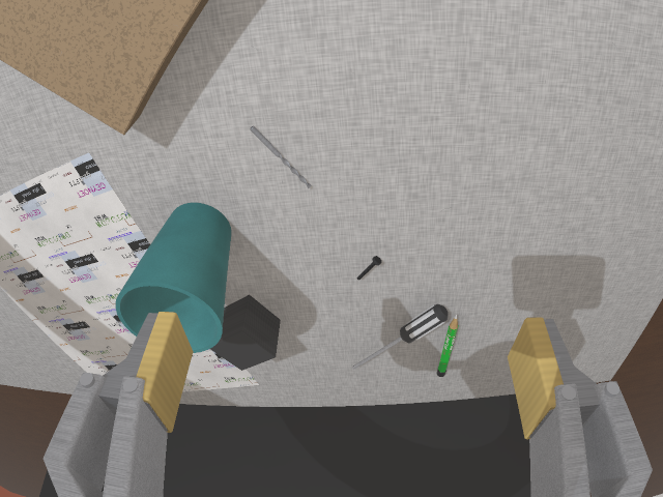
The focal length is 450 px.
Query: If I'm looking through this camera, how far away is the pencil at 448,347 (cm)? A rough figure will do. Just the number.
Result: 39
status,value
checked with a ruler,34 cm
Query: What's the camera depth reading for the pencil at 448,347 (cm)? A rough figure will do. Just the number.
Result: 34
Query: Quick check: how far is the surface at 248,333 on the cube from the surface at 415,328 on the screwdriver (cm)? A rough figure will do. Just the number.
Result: 12
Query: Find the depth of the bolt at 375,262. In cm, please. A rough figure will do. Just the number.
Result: 28
